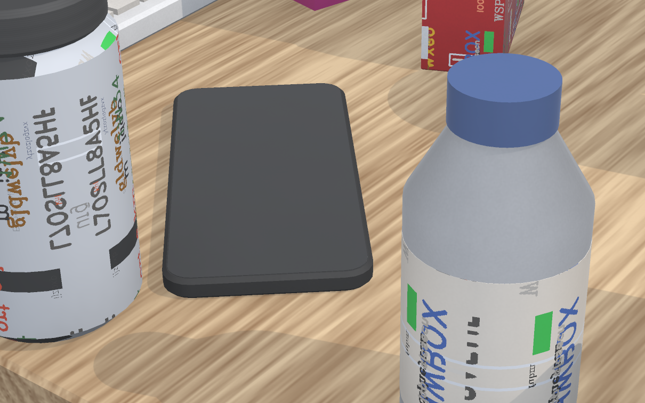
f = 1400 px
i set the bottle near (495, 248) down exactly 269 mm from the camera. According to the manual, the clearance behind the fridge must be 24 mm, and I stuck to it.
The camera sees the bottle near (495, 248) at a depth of 269 mm.
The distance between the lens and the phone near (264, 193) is 395 mm.
